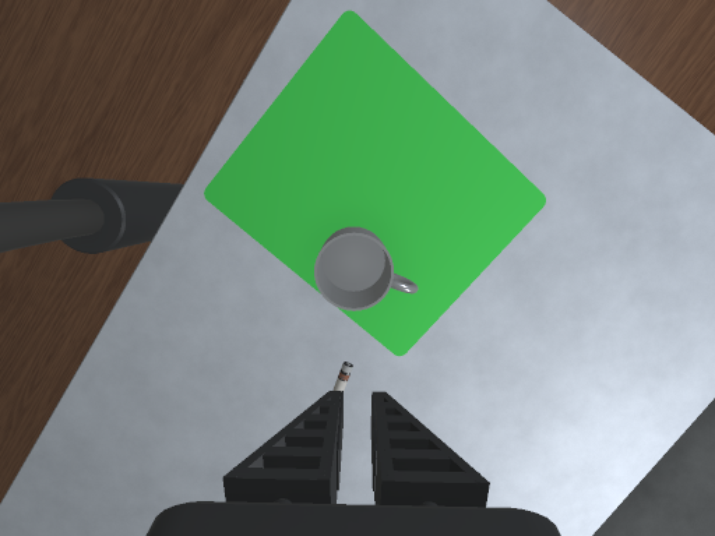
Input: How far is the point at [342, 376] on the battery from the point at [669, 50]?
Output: 162 cm.
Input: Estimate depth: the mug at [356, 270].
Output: 49.4 cm.
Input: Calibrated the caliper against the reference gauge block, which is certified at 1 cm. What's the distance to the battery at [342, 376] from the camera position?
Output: 51 cm.
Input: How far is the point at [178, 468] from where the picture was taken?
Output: 54.7 cm.
